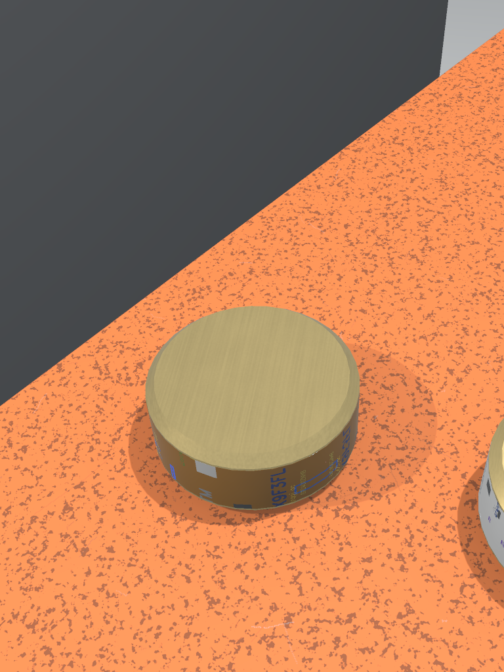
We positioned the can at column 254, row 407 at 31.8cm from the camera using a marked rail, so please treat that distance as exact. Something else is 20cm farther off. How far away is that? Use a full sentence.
It works out to 51.8cm.

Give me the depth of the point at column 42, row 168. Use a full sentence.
The range from the camera to the point at column 42, row 168 is 67.1cm.

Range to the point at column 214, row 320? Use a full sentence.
Seen from the camera, the point at column 214, row 320 lies at a depth of 35.2cm.

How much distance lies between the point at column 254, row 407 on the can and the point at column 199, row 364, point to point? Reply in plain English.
Straight-line distance, the point at column 254, row 407 on the can to the point at column 199, row 364: 3.2cm.

